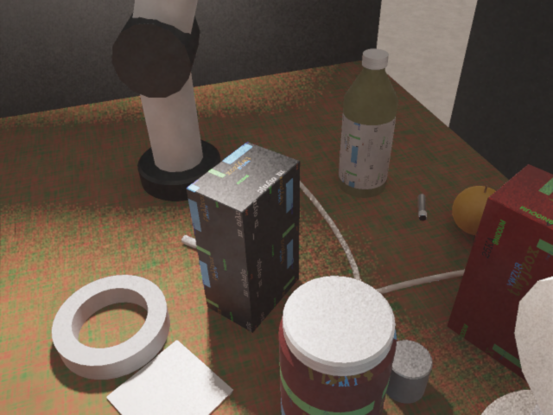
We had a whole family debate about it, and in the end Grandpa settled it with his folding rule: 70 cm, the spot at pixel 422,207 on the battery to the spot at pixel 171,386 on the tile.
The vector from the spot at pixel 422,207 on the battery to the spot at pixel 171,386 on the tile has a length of 70 cm.
